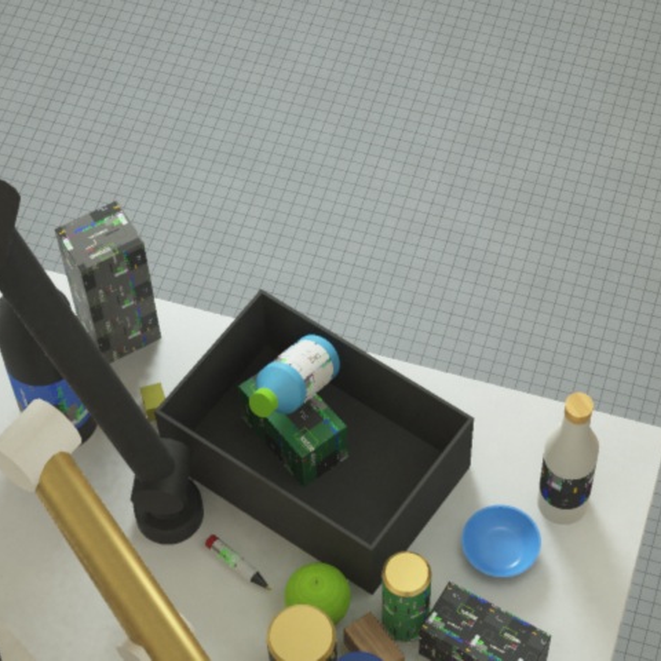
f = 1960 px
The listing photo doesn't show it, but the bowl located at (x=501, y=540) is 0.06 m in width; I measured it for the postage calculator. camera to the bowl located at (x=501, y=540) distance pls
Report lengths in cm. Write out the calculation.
True span = 6.0 cm (given)
Edge pixels: (474, 514), (527, 567)
Span in the image = √((527 − 474)² + (567 − 514)²) = 75 px
Depth = focal length × true span / span in the image = 1960 × 6.0 / 75 = 156.8 cm
